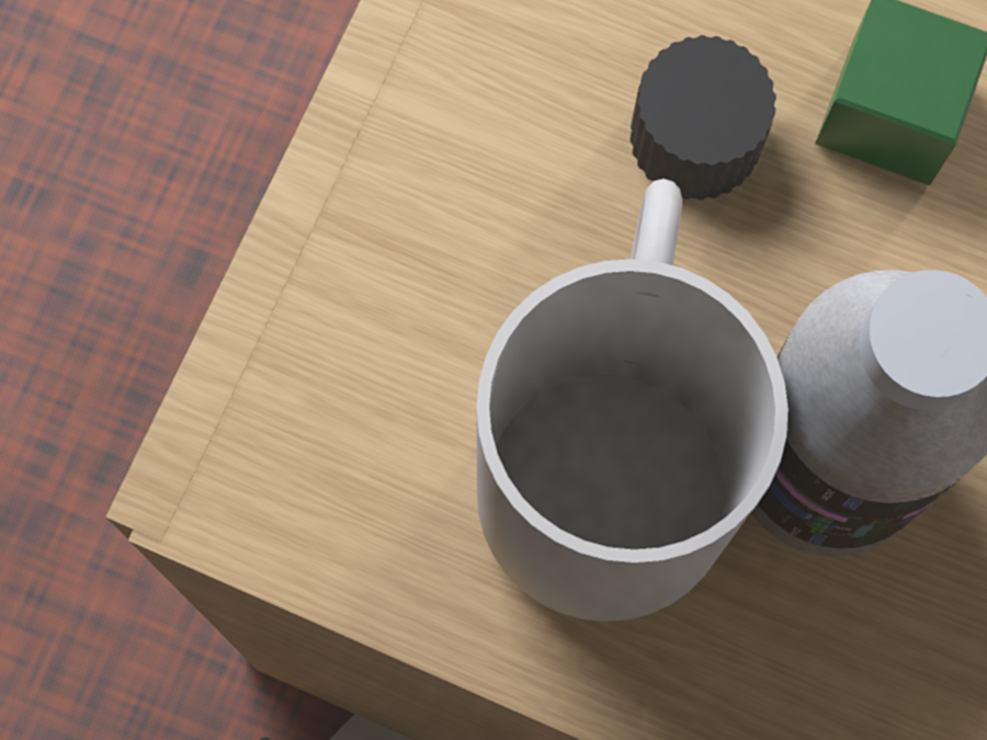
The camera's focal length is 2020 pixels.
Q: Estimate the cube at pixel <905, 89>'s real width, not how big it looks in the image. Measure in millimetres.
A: Around 38 mm across.
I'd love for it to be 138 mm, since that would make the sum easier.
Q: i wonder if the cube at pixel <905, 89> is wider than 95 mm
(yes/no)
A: no
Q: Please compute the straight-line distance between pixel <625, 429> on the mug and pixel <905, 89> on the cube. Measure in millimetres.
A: Straight line: 129 mm.
